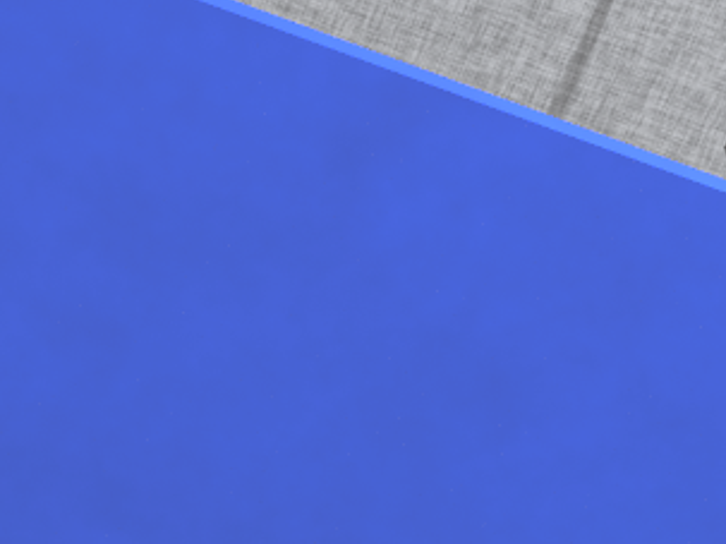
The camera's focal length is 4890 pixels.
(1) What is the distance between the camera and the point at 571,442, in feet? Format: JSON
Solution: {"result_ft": 9.1}
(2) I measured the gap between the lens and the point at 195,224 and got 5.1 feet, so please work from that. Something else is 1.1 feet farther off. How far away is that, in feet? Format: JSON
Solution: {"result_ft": 6.2}
